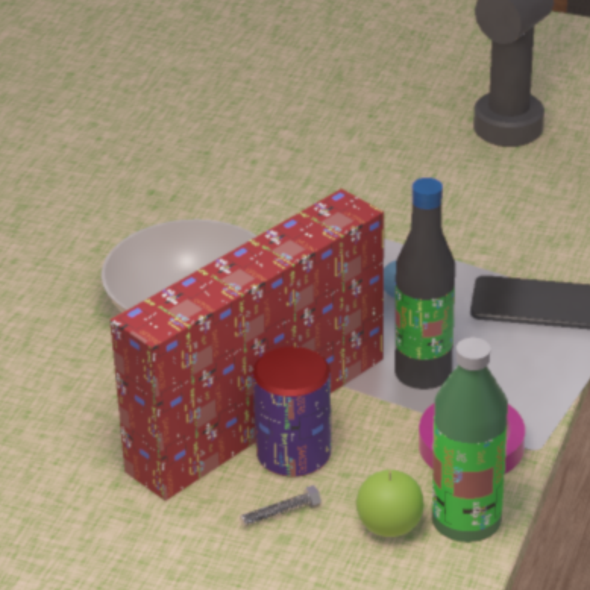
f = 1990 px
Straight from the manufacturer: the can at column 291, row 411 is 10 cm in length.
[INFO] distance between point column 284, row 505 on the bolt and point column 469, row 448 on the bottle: 16 cm.
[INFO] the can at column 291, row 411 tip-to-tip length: 10 cm.
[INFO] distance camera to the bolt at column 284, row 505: 148 cm.
